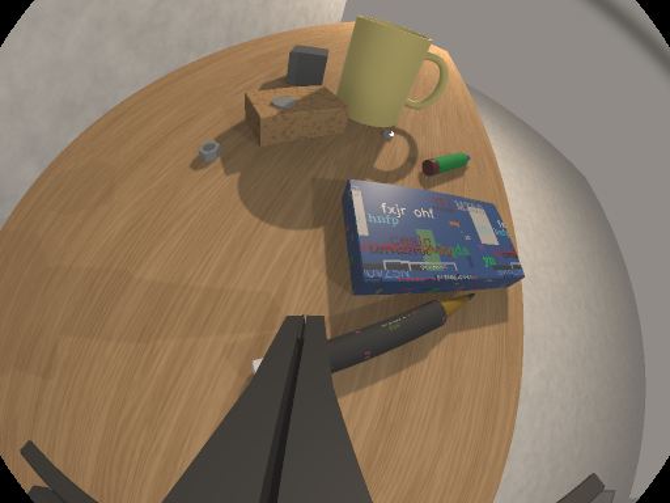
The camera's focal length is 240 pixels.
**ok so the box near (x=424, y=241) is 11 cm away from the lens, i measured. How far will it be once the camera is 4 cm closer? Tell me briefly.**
Going by the figure you gave, it's 7 cm.

